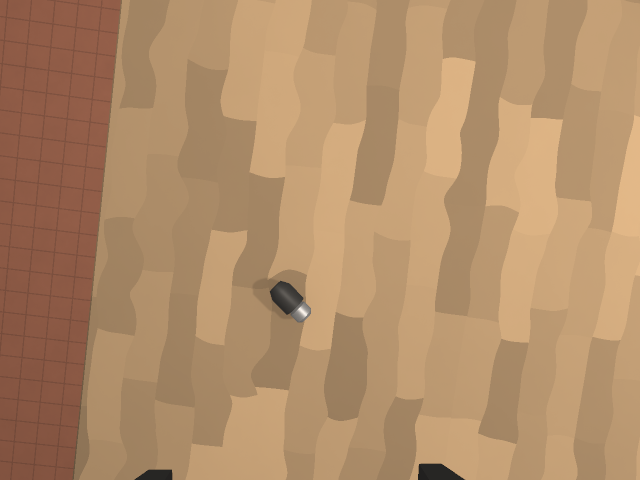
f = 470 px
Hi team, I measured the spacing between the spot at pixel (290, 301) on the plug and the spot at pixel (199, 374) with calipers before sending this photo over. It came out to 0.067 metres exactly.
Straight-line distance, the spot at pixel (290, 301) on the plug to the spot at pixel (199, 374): 0.067 metres.
